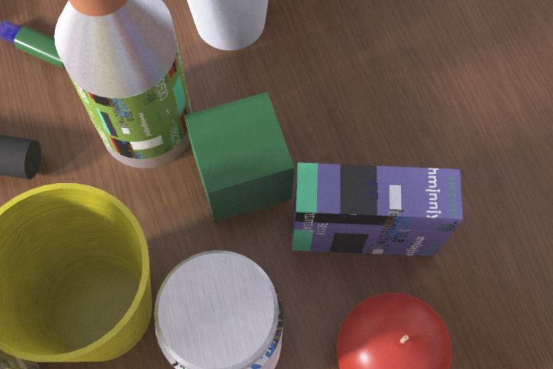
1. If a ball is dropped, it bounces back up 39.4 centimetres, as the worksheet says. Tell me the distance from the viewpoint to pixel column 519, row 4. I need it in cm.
Looks like 50.5 centimeters.
